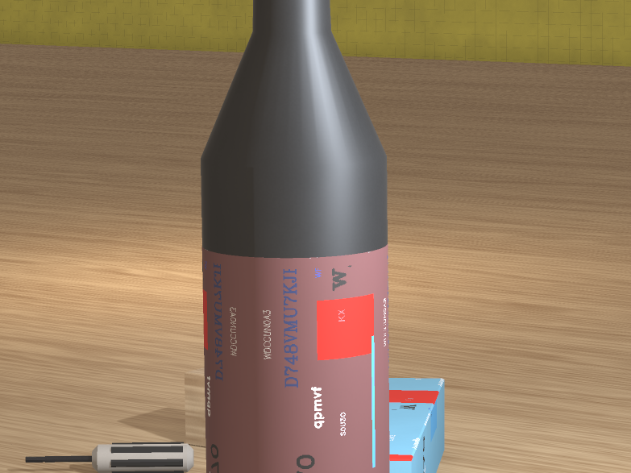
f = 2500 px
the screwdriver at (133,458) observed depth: 49.7in
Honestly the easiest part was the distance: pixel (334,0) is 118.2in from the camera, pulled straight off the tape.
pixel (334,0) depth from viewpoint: 118.2in
